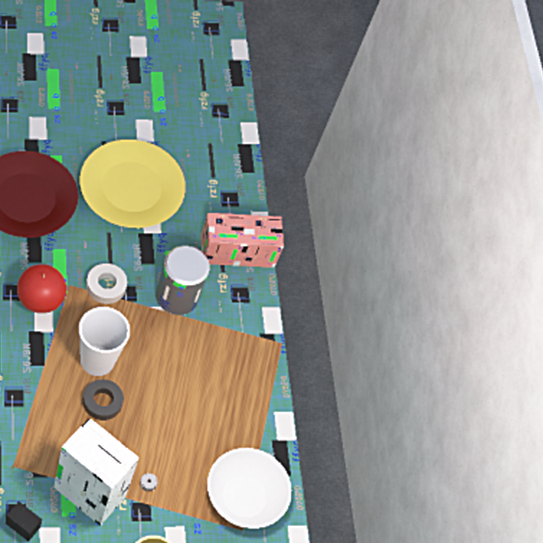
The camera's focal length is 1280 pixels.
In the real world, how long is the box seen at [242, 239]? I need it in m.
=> approximately 0.14 meters
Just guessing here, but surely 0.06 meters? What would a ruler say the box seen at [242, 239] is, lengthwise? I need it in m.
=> approximately 0.14 meters
